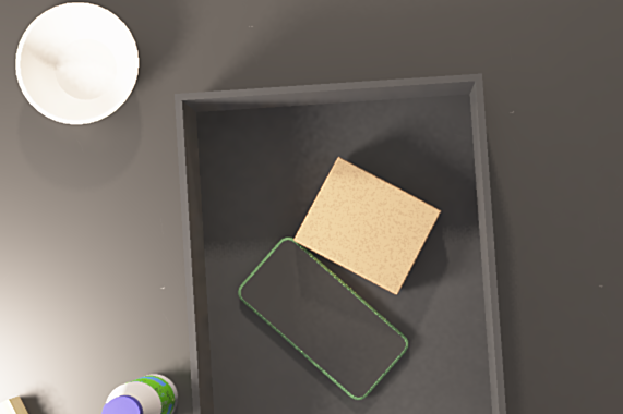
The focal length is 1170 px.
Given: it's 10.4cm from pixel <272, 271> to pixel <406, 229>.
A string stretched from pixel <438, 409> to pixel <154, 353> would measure 21.3cm.
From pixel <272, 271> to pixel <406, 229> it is 10.4cm.
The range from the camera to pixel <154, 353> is 86.9cm.
